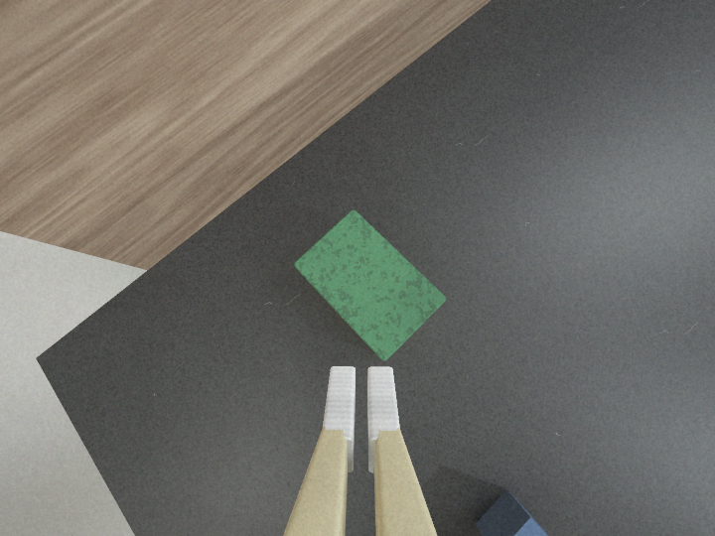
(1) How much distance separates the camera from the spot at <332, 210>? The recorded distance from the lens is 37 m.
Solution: 37 m can't be right. It looks like about 0.26 m.
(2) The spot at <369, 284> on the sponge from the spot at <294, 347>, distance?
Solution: 0.09 m.
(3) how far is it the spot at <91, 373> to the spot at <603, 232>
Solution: 0.44 m.
